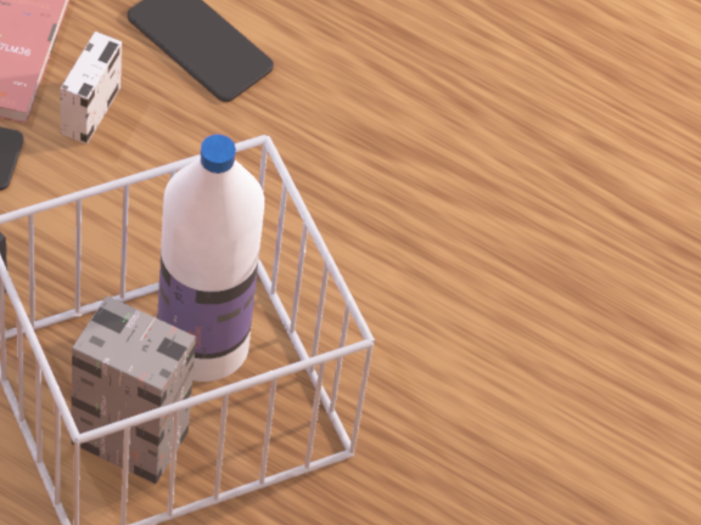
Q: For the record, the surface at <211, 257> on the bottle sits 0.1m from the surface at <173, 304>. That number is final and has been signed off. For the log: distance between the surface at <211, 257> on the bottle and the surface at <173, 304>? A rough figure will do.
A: 0.1m
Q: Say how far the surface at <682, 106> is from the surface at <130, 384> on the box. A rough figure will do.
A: 0.7m
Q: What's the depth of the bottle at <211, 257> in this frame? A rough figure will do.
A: 2.4m
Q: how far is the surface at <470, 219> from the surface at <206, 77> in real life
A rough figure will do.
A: 0.3m
